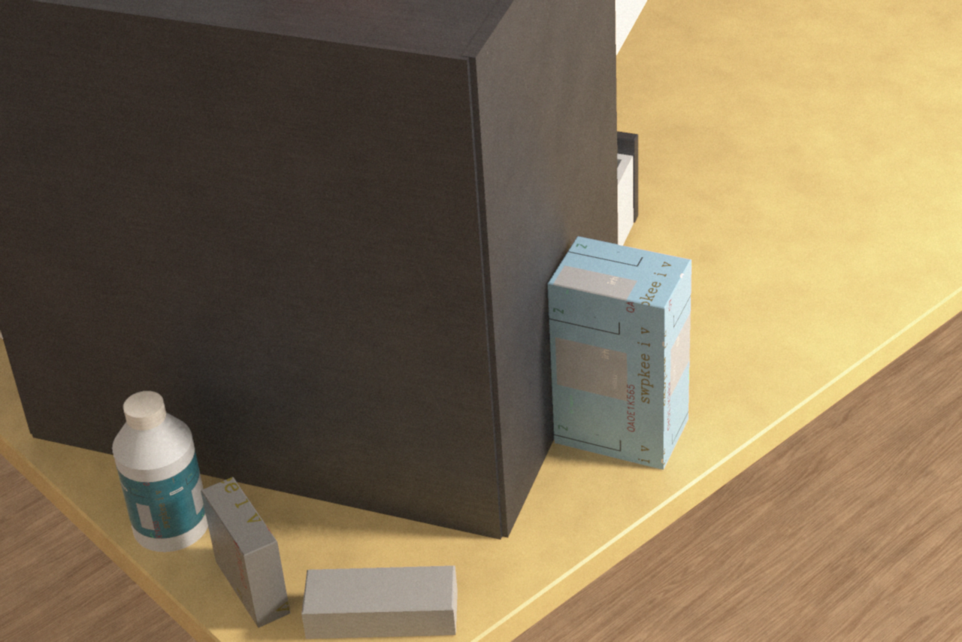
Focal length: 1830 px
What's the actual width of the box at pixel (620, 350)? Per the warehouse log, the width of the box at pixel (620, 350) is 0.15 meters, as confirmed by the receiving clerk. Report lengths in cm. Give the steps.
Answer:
Real size ~ 15.0 cm (from the question)
Answer: 15.0 cm
